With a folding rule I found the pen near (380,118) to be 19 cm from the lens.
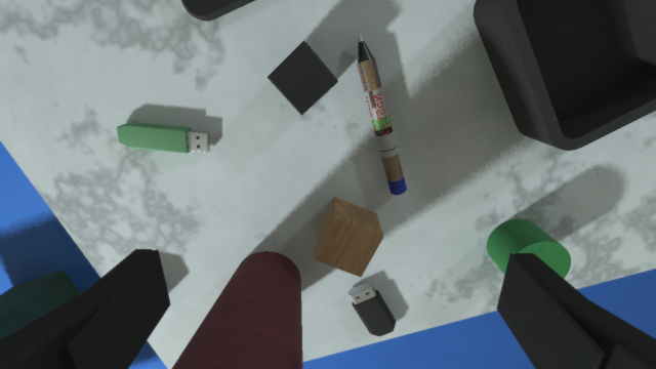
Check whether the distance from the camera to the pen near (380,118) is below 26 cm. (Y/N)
Y
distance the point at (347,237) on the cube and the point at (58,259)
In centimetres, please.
The segment joining the point at (347,237) on the cube and the point at (58,259) has a length of 138 cm.
